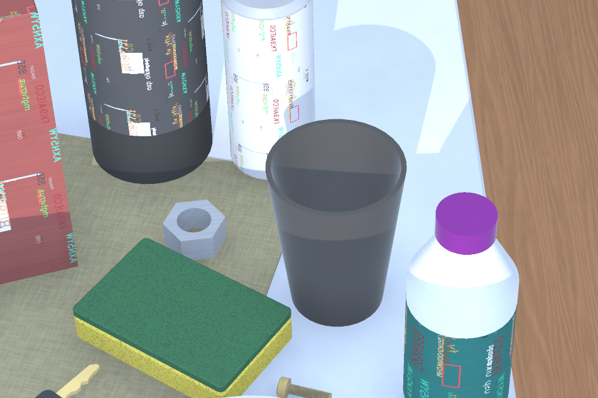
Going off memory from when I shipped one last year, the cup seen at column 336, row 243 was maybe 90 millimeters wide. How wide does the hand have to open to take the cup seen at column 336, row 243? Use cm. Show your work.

Depth ≈ 92.6 cm
Endpoints: (278, 234), (399, 209)
Size in the image = √((399 − 278)² + (234 − 209)²) = 124 px
Focal length ≈ 1720 px
True size = depth × size in the image ÷ focal length = 92.6 × 124 ÷ 1720 = 6.7 cm
